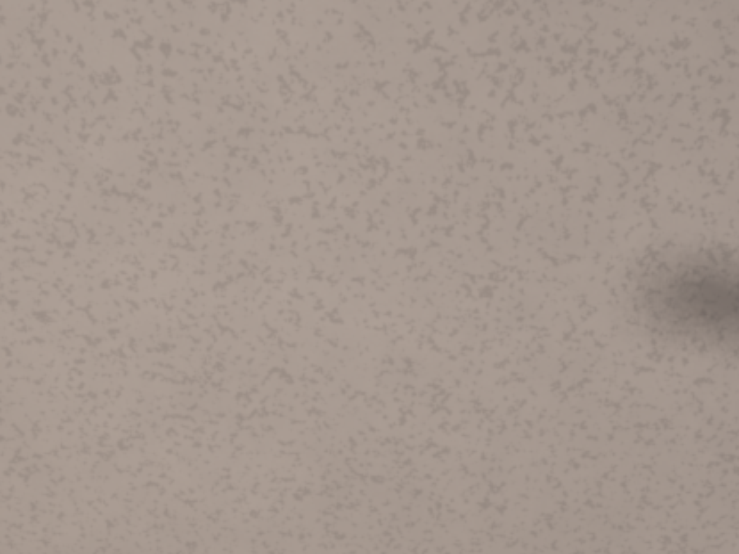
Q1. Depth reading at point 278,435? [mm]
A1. Relative to the camera, point 278,435 sits at a depth of 254 millimetres.

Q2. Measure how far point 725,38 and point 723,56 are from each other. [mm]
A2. The vector from point 725,38 to point 723,56 has a length of 3 millimetres.

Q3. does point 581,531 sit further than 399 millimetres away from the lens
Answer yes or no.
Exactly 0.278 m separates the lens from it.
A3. no

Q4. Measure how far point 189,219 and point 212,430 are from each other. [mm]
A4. The 3D distance between point 189,219 and point 212,430 comes to 63 millimetres.

